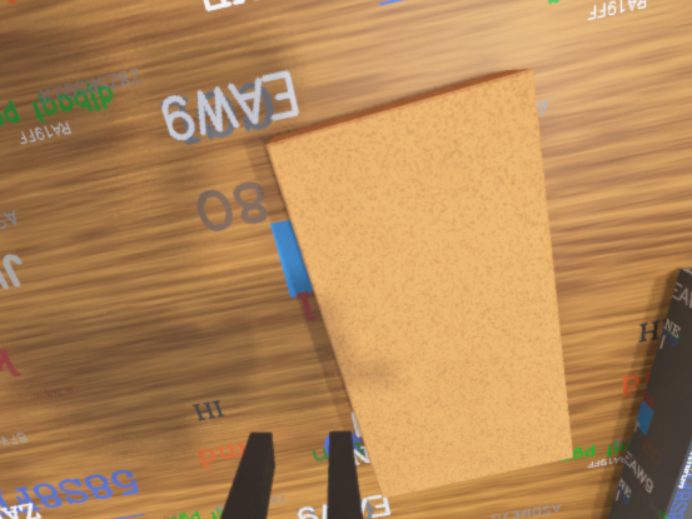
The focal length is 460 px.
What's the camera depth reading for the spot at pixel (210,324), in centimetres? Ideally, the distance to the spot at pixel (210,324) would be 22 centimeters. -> 18.2 cm.
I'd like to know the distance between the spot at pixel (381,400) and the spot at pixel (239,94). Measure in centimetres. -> 11.7 cm.
